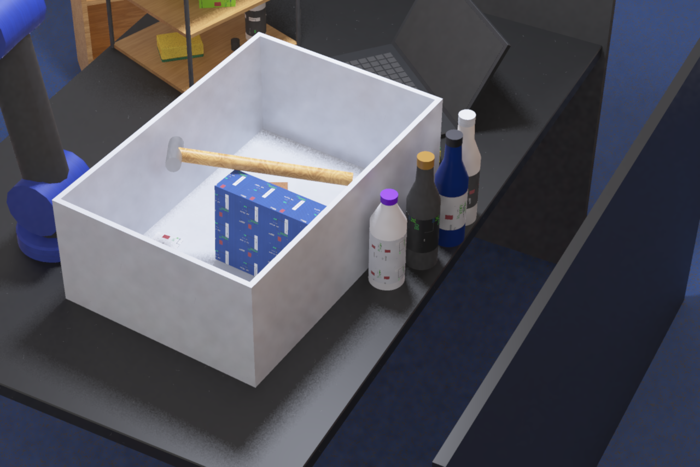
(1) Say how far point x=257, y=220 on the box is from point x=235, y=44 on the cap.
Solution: Around 71 centimetres
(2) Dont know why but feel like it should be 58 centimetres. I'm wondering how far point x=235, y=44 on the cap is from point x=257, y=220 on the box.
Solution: Around 71 centimetres
